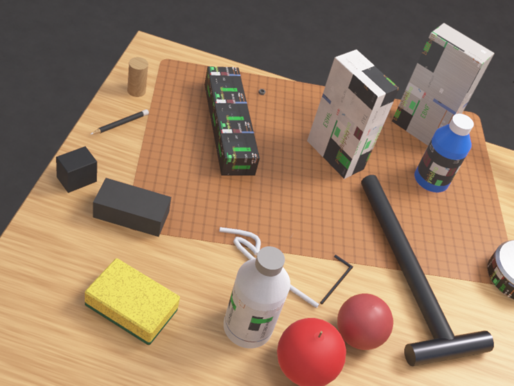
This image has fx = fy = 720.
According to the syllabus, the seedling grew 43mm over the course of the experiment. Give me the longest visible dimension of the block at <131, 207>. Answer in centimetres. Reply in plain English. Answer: It comes to about 9.3 cm.
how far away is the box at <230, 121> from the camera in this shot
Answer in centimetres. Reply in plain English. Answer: 103.4 cm, roughly.
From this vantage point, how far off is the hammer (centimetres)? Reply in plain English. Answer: The camera is 91.4 cm from the hammer.
